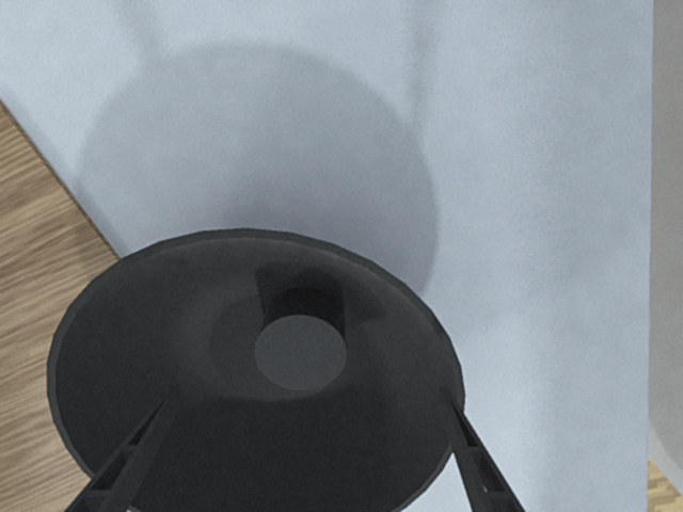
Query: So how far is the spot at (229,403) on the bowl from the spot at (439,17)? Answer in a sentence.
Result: They're about 18.9 centimeters apart.
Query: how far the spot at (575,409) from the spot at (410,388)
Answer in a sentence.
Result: It comes to 10.8 centimeters.
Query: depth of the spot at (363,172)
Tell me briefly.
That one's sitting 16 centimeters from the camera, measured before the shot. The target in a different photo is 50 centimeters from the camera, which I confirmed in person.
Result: Depth: 16 centimeters.
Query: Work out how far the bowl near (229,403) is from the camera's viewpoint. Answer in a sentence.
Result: It's 19.6 centimeters away.
